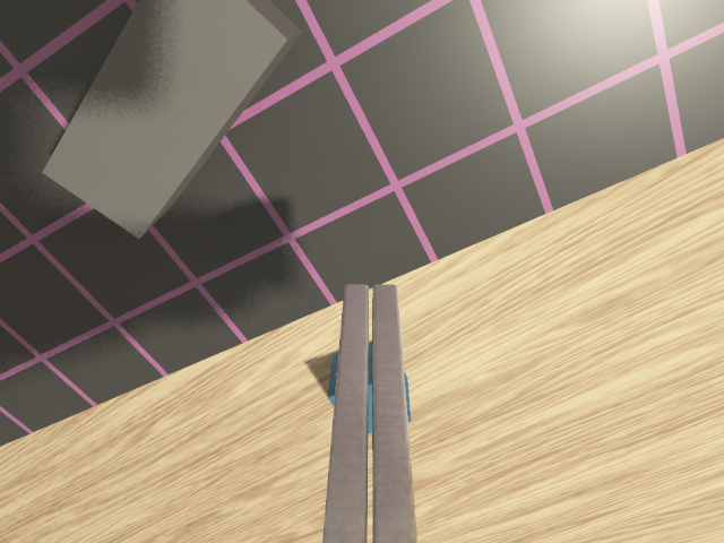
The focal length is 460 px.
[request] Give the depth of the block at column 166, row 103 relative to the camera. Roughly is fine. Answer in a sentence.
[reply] The z-distance from the camera to the block at column 166, row 103 is 5 inches.
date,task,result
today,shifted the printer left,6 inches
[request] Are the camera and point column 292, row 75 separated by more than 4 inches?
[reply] yep
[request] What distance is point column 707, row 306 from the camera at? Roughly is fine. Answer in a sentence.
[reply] Point column 707, row 306 has a depth from the camera of 8 inches.
